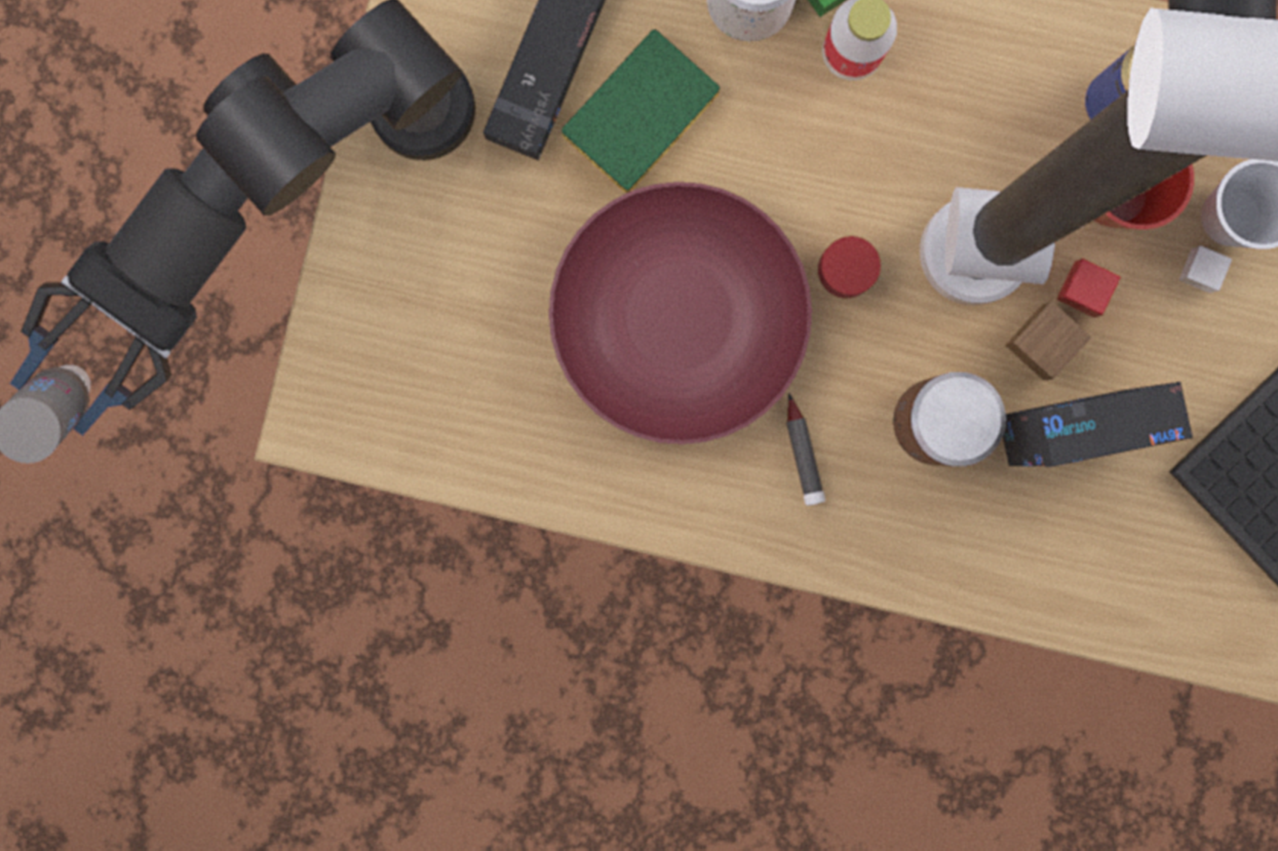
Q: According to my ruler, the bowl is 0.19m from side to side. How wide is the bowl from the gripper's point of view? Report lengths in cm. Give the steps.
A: True span ≈ 19.0 cm, as given
Answer: 19.0 cm
